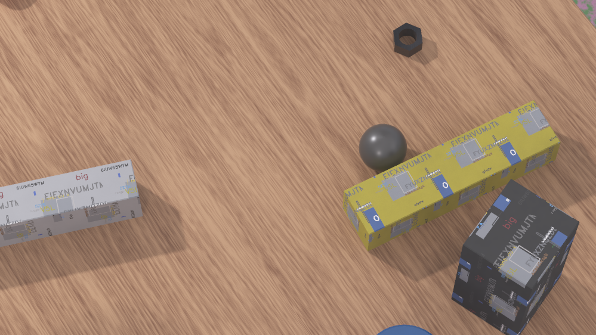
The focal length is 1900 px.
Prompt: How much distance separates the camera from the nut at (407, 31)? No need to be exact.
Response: Around 1.7 m.

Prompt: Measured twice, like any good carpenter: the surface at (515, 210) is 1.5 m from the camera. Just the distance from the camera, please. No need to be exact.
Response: 1.5 m.

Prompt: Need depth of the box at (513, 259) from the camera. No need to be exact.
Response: Around 1.5 m.

